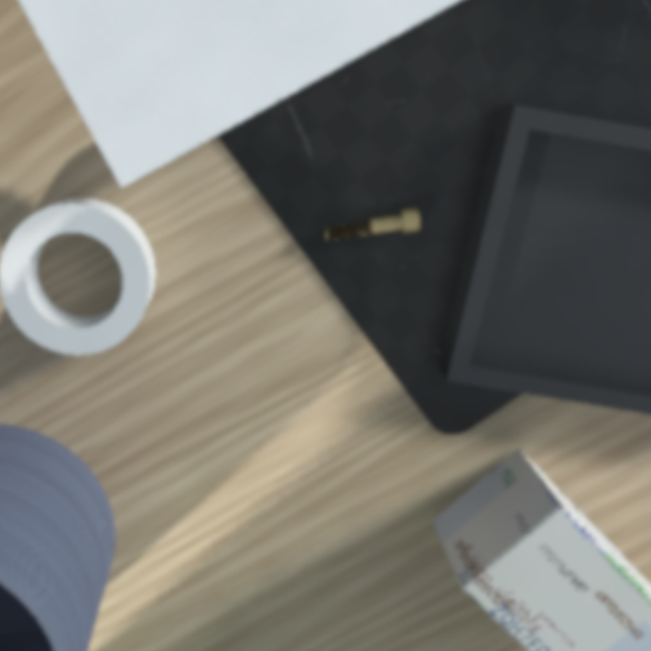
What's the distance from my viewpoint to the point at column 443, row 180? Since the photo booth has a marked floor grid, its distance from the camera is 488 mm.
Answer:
The point at column 443, row 180 sits 488 mm from the camera.
